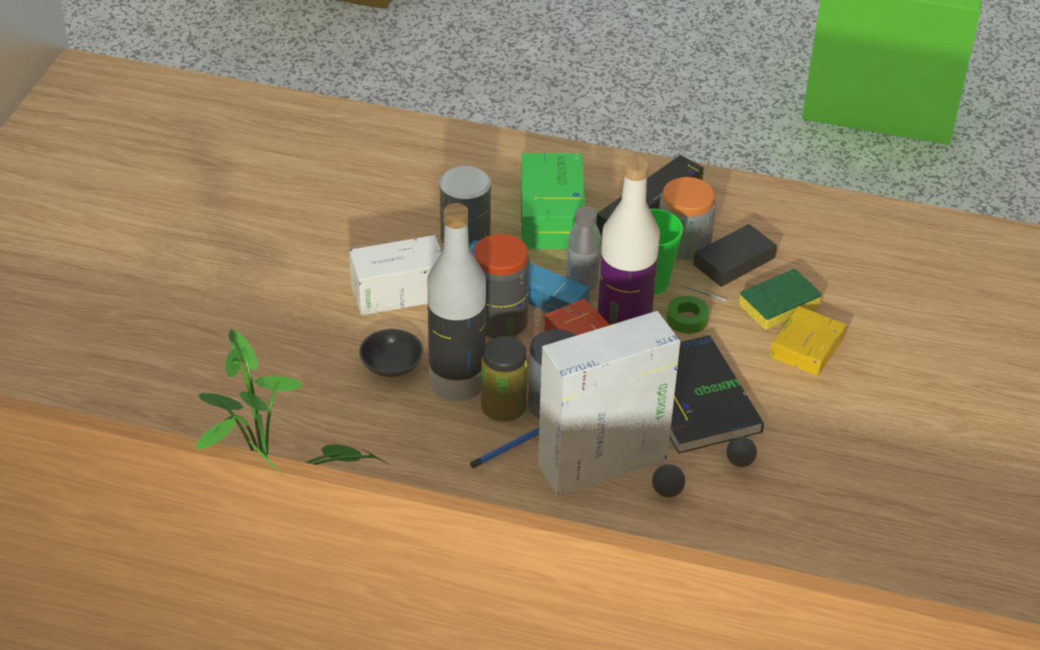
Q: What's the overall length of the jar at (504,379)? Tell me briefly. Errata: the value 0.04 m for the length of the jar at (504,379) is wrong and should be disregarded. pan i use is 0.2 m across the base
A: I'd say 0.12 m.
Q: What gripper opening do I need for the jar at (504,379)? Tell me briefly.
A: About 0.06 m.
